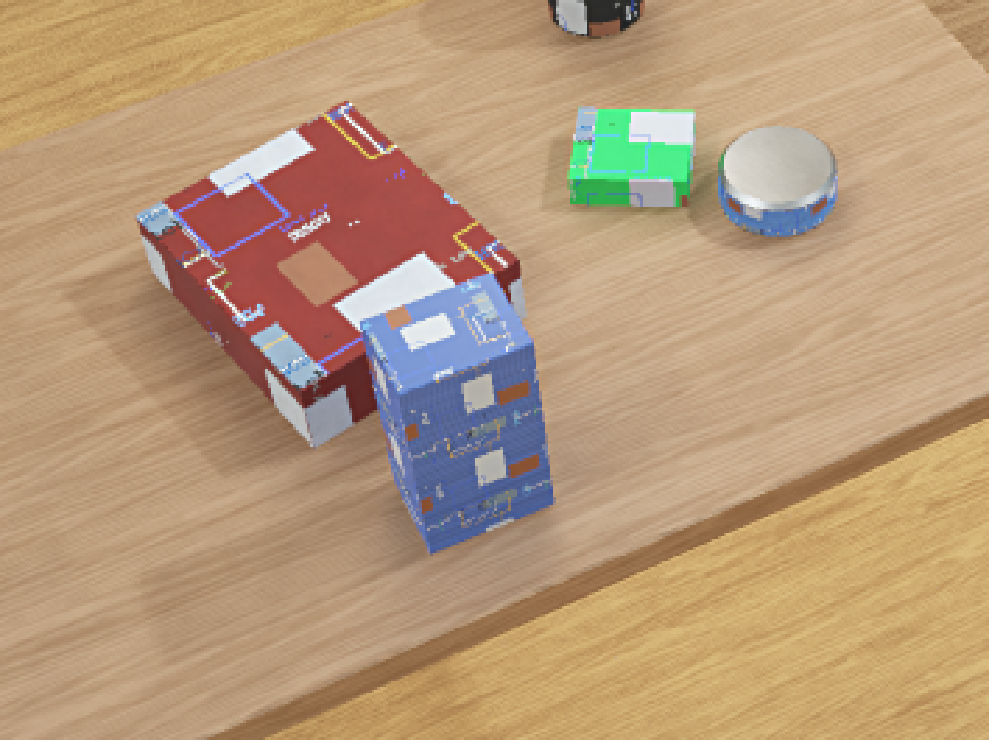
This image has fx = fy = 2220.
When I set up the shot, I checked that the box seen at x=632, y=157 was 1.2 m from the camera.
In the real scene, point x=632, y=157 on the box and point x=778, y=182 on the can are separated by 0.08 m, point to point.
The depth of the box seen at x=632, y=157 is 1.2 m.
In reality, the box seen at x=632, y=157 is 0.06 m wide.
